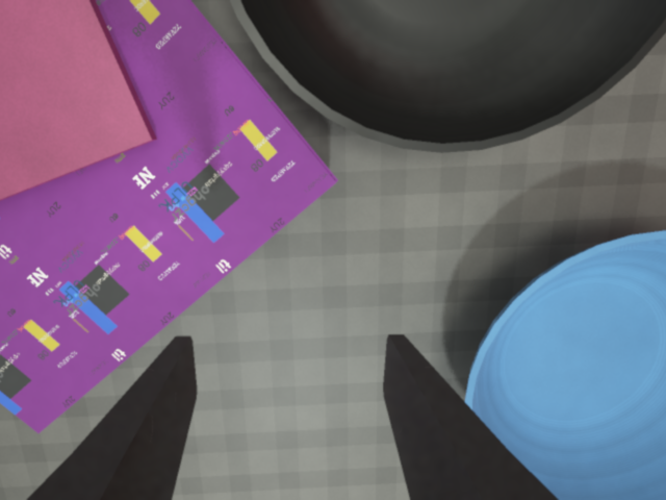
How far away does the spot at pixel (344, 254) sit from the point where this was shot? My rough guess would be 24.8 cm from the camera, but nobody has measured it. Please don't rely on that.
19.2 cm

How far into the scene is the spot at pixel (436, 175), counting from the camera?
18.6 cm

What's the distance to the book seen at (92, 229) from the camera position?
14.5 cm

